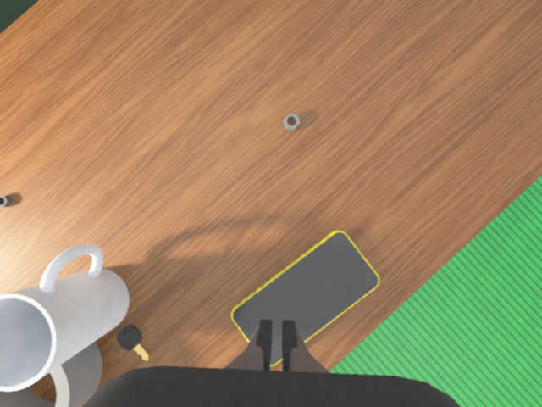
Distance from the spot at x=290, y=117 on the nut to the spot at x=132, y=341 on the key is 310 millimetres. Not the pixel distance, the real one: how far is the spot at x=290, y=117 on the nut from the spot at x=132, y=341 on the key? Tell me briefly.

310 millimetres

